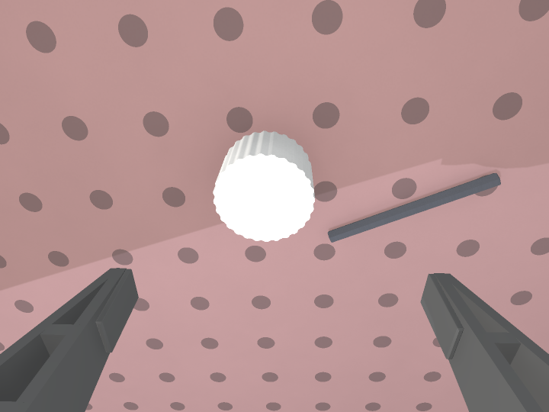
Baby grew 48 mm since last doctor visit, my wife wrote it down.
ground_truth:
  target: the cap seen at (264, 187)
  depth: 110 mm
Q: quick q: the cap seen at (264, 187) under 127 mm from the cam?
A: yes
